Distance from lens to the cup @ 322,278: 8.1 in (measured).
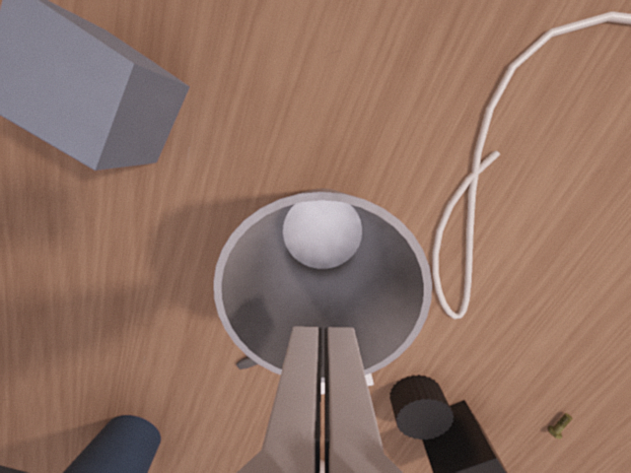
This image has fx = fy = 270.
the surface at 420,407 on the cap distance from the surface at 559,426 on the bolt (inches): 6
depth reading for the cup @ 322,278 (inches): 8.1
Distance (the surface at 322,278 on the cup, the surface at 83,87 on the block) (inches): 6.8
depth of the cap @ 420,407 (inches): 9.2
